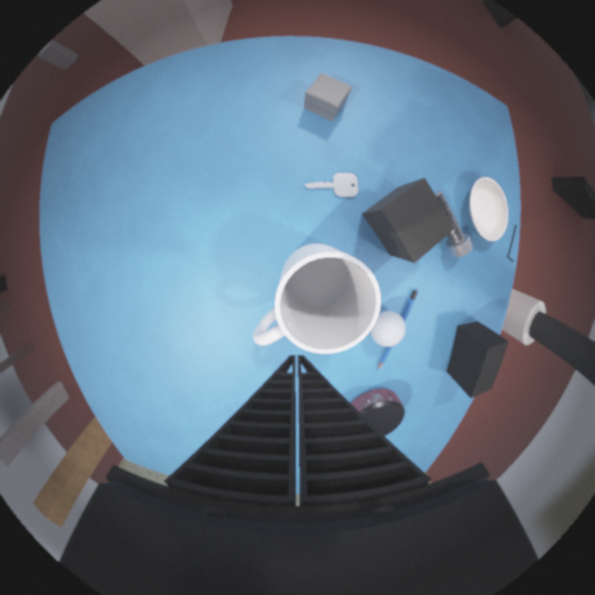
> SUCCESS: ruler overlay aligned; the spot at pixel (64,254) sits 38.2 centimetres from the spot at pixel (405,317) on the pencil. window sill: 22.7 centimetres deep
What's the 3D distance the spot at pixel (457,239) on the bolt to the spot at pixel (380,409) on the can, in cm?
Roughly 17 centimetres.
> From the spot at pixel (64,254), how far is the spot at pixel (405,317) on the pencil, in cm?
38.2 centimetres.
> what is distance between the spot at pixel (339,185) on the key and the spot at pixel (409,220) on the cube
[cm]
Roughly 6 centimetres.
